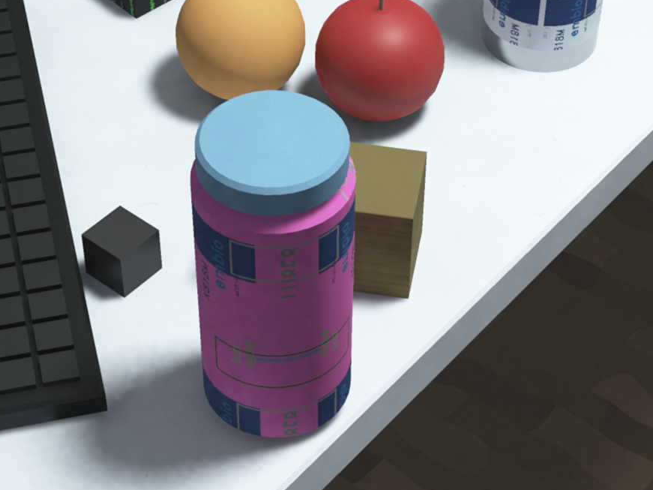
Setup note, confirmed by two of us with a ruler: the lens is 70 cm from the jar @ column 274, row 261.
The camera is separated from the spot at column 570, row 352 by 191.2 cm.
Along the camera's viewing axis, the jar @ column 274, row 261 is 70 cm out.
